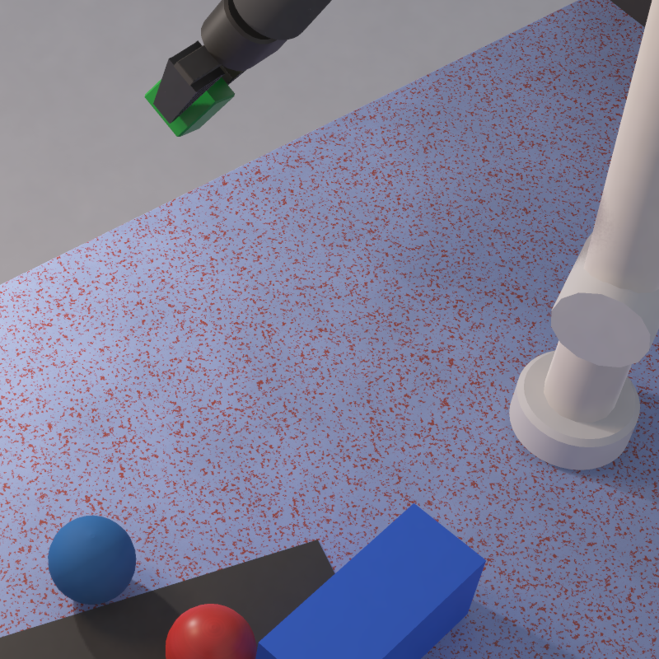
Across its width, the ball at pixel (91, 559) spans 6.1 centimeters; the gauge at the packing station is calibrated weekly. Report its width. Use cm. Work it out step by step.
Real size ≈ 6.1 cm (your figure)
There's nothing to calculate: the width is 6.1 cm.
